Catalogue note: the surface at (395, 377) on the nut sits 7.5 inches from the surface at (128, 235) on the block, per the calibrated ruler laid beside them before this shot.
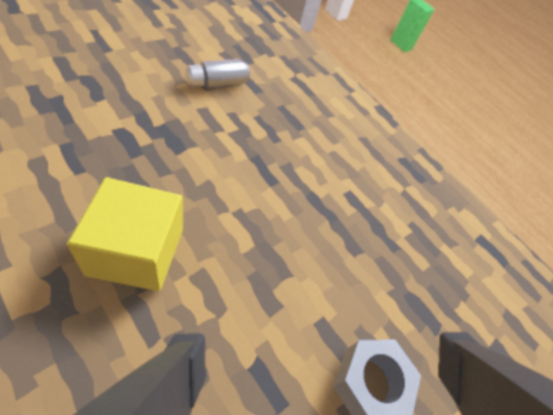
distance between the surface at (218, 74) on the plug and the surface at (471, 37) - 115.6 inches
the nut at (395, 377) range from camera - 9.3 inches
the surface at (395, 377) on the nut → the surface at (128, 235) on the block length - 7.5 inches
